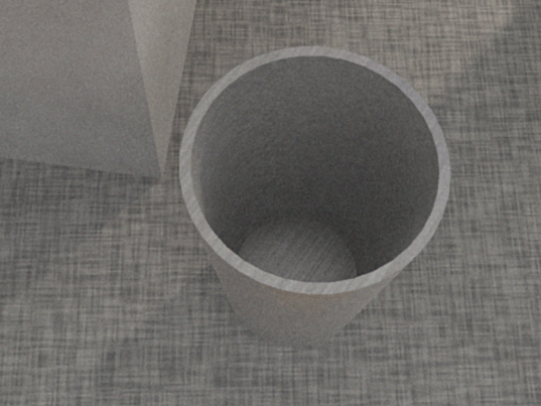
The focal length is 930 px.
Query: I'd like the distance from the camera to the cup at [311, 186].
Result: Maybe 12.8 in.
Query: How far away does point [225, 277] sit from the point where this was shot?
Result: About 10.5 in from the camera.
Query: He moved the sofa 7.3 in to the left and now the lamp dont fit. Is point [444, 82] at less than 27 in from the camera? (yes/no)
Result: yes
